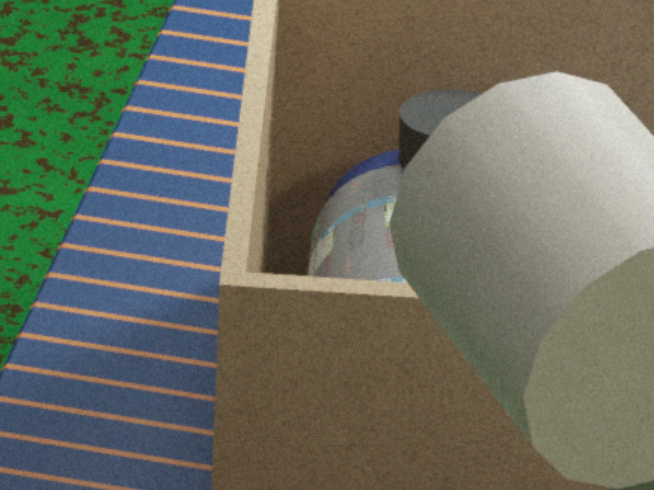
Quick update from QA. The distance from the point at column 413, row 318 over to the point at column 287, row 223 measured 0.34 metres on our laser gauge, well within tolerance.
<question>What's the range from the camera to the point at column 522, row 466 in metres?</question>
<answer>That's 1.93 metres.</answer>
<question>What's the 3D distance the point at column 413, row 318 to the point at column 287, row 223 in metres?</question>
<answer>The answer is 0.34 metres.</answer>
